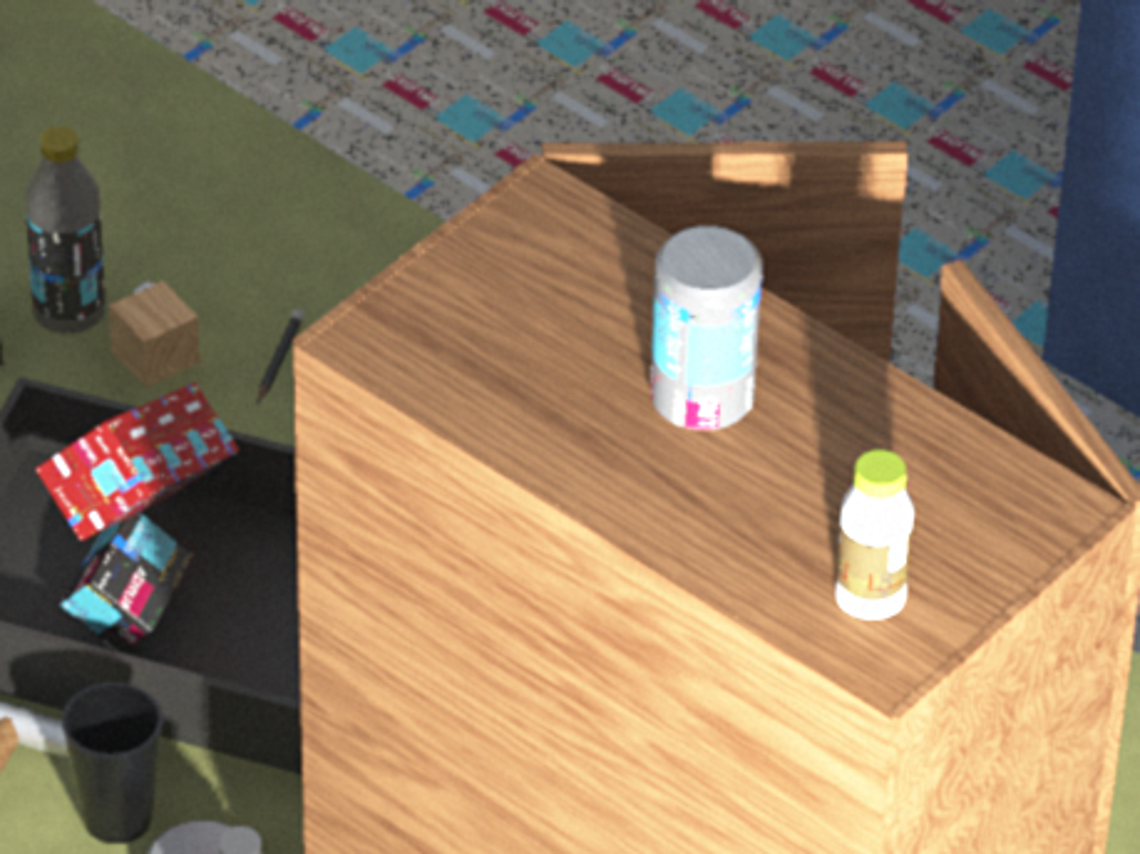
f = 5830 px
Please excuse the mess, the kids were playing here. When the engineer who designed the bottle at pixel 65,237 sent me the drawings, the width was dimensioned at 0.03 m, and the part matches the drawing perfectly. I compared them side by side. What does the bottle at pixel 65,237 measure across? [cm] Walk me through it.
Actual size ~ 3.0 cm (your figure)
So the width is 3.0 cm.
